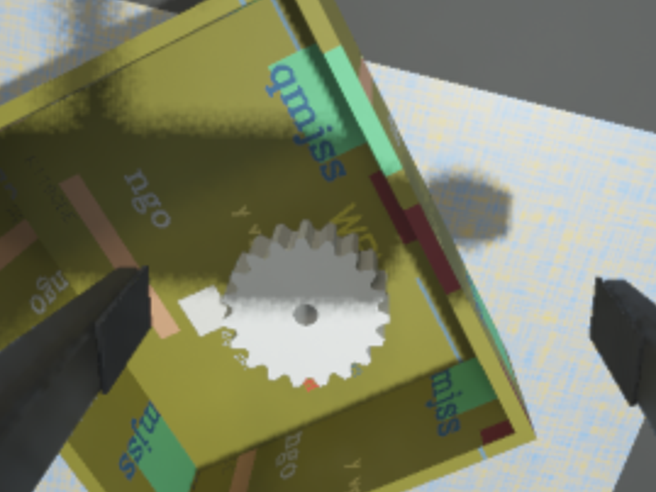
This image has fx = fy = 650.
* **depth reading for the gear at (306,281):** 20.7 cm
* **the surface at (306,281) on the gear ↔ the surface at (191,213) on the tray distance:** 4.4 cm
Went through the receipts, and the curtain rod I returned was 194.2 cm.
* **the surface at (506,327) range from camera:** 22.9 cm
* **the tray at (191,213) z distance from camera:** 21.5 cm
